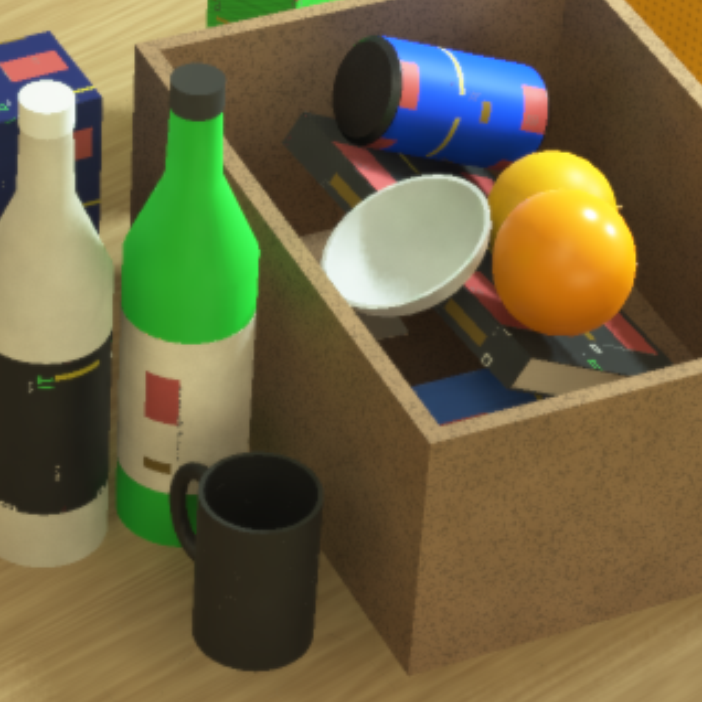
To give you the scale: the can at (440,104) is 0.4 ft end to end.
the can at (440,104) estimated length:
0.4 ft.
